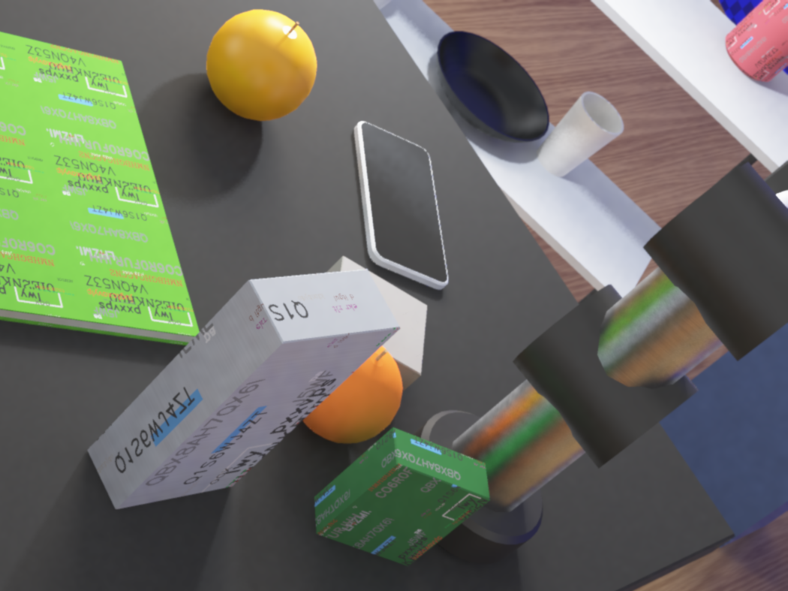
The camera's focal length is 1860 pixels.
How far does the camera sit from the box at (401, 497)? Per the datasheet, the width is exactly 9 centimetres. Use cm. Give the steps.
Physical size = 9.0 cm (as stated)
Opposite edges: (350, 544), (455, 451)
Size in the image = √((455 − 350)² + (544 − 451)²) = 140 px
Distance = focal length × physical size ÷ size in the image = 1860 × 9.0 ÷ 140 = 119.6 cm
